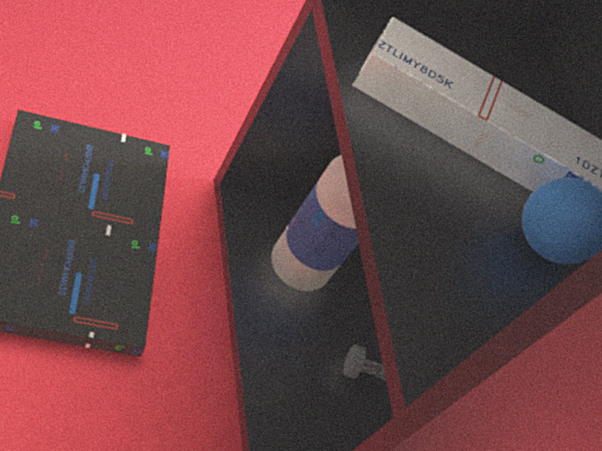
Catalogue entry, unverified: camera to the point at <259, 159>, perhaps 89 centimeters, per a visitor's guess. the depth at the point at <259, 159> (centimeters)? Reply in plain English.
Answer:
It's roughly 87 centimeters from the lens.
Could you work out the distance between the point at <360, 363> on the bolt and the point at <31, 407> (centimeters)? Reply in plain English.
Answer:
~27.9 centimeters
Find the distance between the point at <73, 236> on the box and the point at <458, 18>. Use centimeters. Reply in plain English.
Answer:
Roughly 37.5 centimeters.
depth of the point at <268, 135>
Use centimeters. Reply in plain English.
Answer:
Estimated at 83.8 centimeters.
